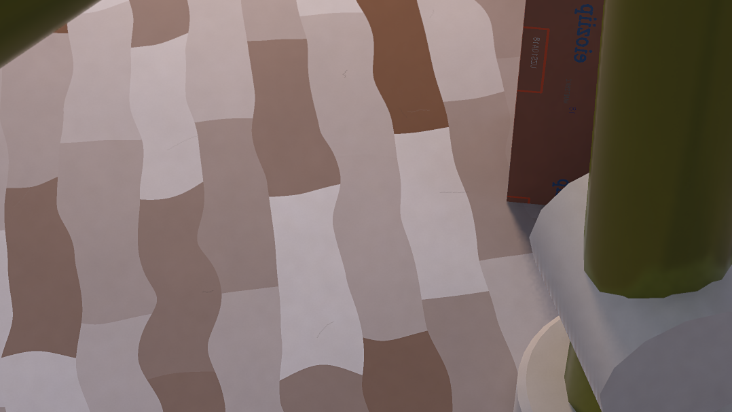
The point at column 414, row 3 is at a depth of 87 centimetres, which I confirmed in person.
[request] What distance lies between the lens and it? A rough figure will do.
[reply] 87 centimetres
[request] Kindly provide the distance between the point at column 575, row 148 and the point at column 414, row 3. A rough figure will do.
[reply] Approximately 17 centimetres
